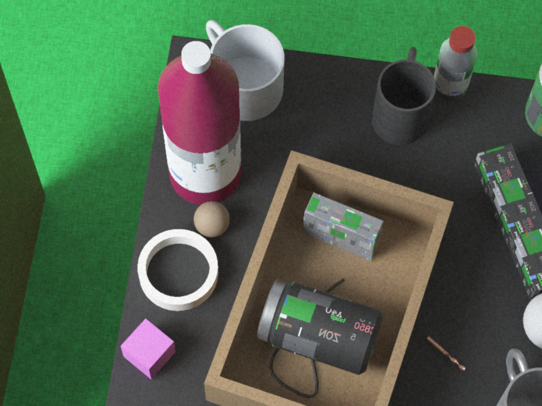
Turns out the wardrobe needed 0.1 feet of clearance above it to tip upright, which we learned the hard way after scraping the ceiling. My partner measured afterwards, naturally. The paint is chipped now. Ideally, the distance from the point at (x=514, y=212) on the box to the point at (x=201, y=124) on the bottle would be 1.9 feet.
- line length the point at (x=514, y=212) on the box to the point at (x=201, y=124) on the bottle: 1.4 feet.
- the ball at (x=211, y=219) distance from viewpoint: 5.8 feet.
